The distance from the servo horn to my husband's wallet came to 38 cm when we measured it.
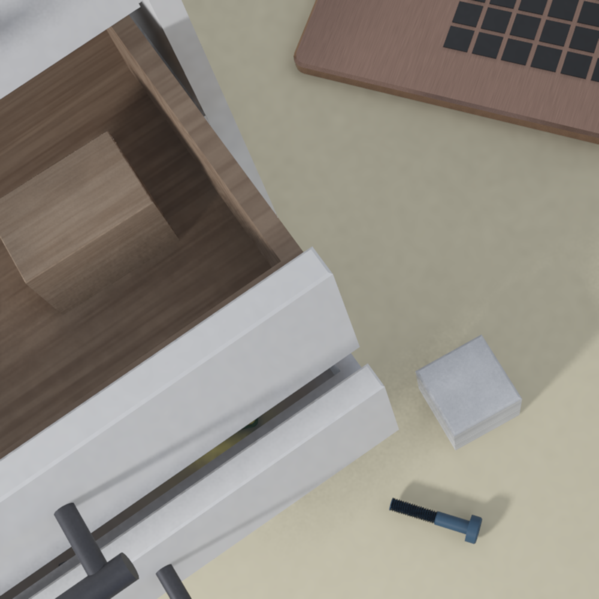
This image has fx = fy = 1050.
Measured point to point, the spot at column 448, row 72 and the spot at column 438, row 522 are 28 cm apart.
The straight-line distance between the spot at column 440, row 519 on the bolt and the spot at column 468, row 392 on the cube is 7 cm.
